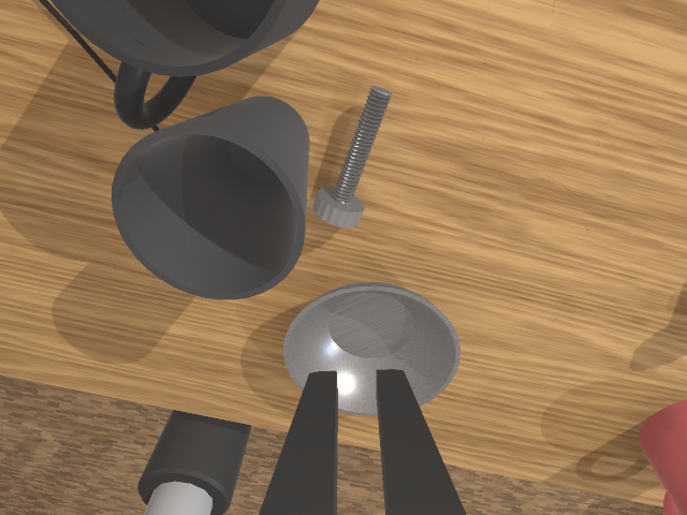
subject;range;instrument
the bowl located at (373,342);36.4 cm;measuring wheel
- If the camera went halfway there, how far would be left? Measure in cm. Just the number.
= 18.2
